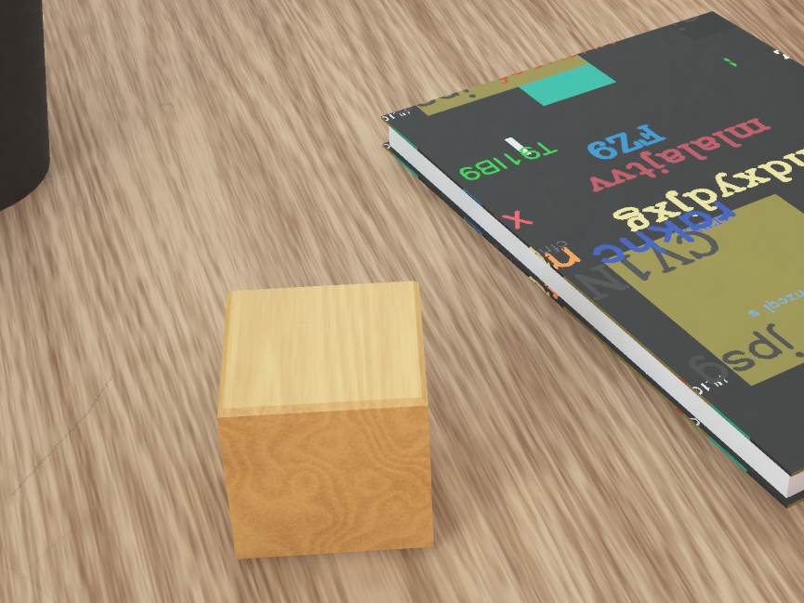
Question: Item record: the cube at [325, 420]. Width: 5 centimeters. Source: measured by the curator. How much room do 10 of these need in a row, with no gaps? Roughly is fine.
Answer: 50 centimeters

